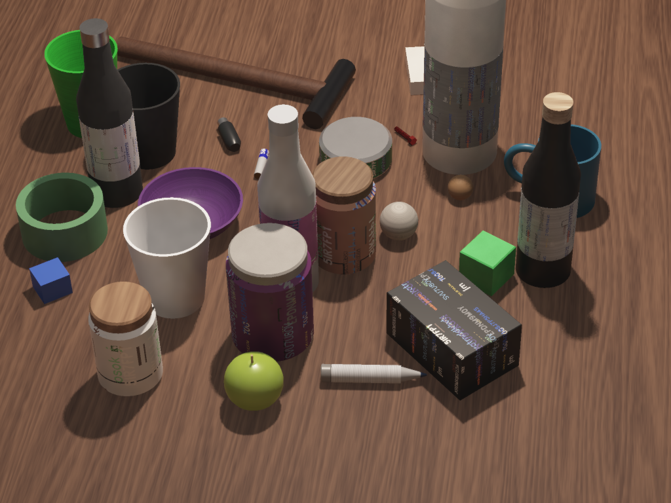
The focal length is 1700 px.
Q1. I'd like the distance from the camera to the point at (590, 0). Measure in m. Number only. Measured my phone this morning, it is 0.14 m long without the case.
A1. 2.22

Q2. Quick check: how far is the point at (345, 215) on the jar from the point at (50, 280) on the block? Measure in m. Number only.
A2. 0.32

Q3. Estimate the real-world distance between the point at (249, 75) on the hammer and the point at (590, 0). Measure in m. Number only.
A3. 0.47

